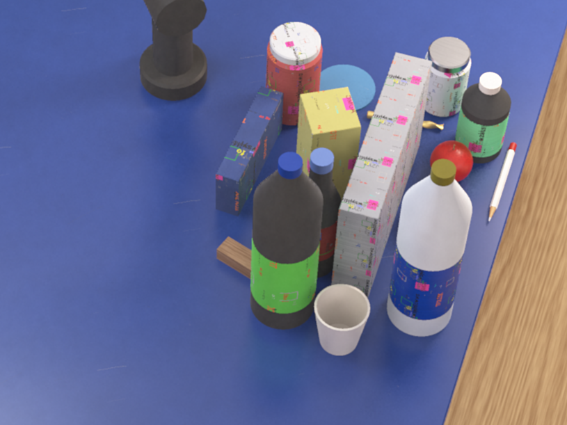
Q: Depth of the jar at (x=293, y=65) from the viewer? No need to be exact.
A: Roughly 2.4 meters from the viewpoint.
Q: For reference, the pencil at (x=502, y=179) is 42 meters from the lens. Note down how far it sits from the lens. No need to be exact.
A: I think there's been a mix-up: it looks like 2.5 meters, not 42 meters.
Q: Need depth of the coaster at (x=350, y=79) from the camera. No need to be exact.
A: I'd estimate 2.6 meters.
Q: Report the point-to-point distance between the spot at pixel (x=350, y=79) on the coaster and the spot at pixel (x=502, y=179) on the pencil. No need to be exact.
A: They're about 0.3 meters apart.
